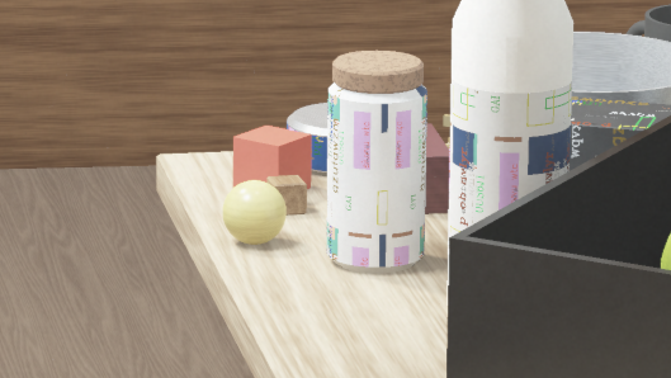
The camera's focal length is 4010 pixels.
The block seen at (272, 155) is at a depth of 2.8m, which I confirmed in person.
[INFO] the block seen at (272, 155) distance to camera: 2.8m
